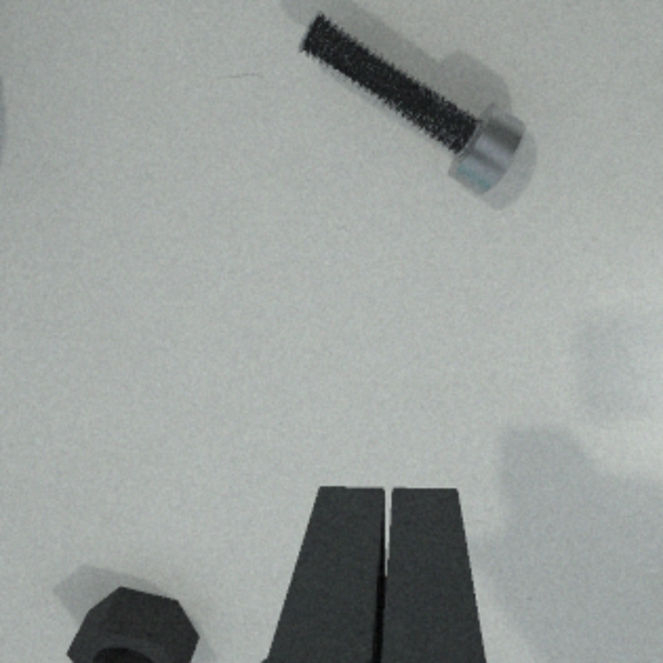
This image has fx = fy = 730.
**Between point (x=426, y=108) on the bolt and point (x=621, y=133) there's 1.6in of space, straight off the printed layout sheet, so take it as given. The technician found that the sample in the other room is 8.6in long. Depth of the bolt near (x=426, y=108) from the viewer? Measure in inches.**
5.5in

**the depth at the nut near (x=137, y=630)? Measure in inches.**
8.7in

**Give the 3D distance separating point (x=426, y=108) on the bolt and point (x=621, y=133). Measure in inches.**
1.6in

